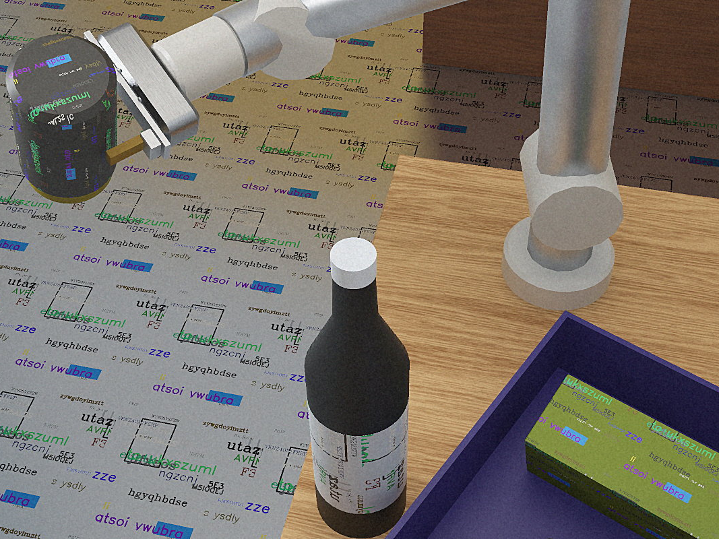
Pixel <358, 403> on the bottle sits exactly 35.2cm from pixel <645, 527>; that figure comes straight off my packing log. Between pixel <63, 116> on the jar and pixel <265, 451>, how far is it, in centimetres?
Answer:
148.6cm
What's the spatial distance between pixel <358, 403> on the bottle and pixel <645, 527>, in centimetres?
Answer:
35.2cm
